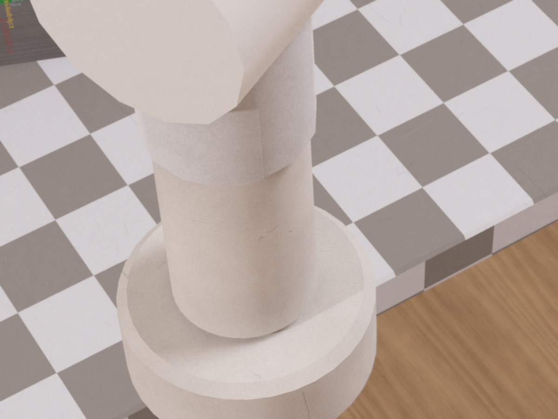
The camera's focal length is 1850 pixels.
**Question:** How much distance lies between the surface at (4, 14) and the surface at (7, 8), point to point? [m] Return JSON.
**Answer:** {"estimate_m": 0.004}

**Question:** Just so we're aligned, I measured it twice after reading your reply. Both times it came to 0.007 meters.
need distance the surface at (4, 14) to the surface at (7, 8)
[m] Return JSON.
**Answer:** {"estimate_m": 0.007}

